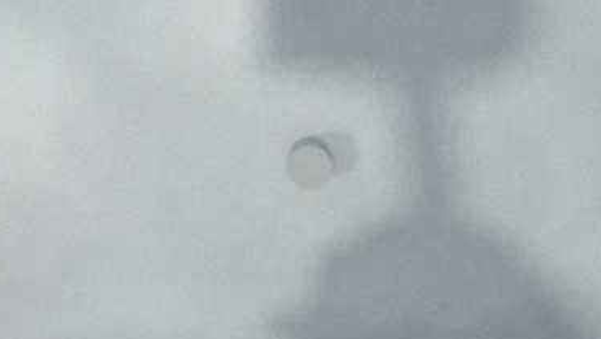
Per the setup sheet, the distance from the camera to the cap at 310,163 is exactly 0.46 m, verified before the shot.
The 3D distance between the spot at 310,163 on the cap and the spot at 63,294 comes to 0.162 m.
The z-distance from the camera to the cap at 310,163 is 0.46 m.
